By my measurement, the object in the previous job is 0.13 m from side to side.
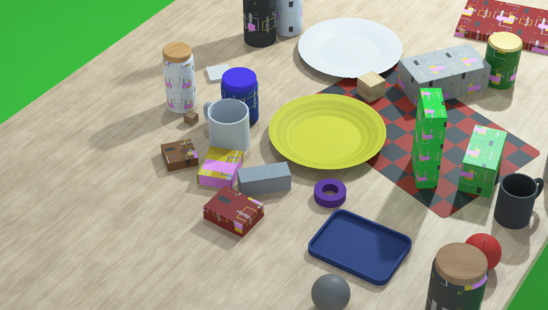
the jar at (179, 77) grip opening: 0.06 m
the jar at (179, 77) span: 0.16 m
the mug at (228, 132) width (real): 0.08 m
